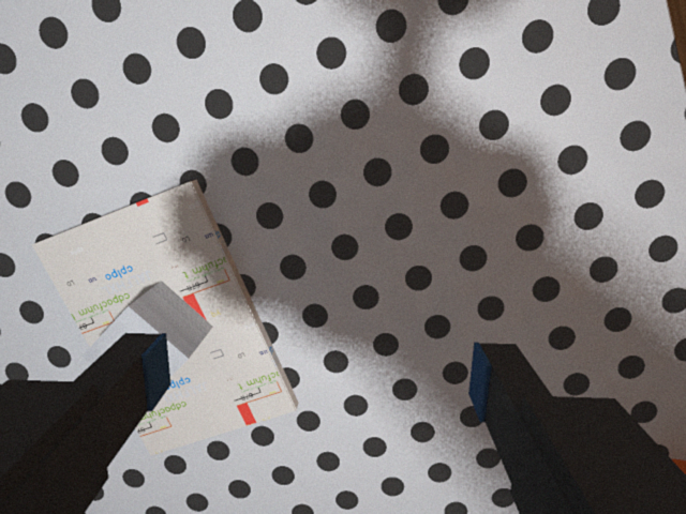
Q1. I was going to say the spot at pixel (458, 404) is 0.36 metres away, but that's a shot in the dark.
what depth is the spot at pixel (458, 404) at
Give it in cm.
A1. 42.8

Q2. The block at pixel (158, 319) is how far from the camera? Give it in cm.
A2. 35.6

